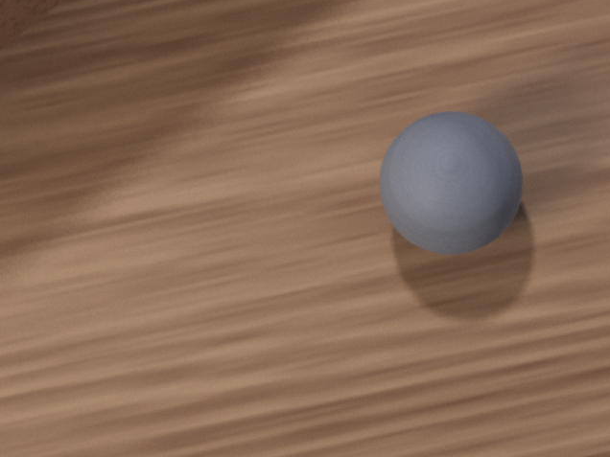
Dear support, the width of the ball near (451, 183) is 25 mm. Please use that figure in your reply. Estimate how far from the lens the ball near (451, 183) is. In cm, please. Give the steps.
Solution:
Real size: about 2.5 cm (as stated)
Opposite edges: (381, 193), (520, 172)
Size in pixels = sqrt((520 - 381)^2 + (193 - 172)^2) = 141 px
Focal length: about 2300 px
Distance from the camera = focal length * real size / size in pixels = 2300 * 2.5 / 141 = 40.8 cm
